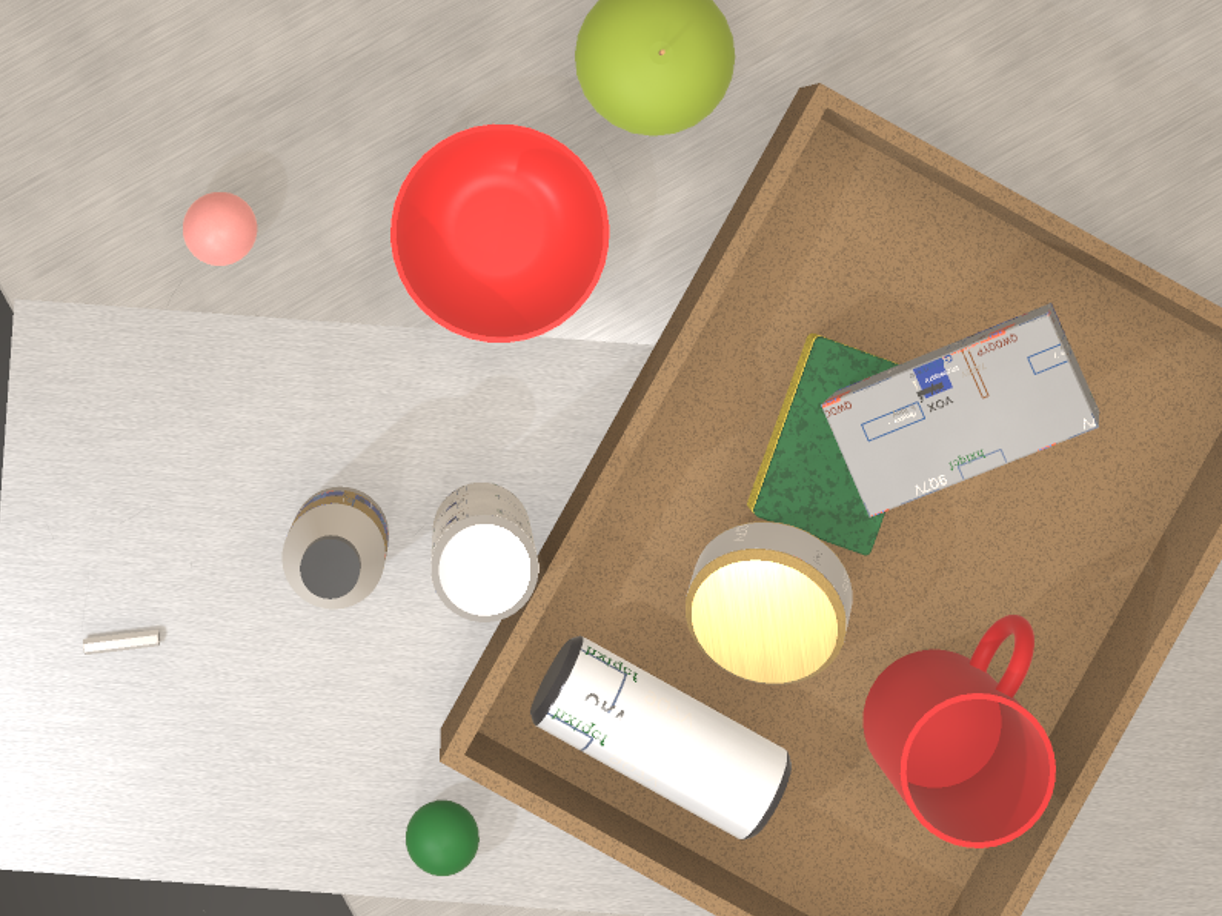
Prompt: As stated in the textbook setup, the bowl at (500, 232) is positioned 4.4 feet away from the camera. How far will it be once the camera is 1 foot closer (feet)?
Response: 3.4 feet.

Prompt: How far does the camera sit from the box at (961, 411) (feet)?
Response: About 4 feet.

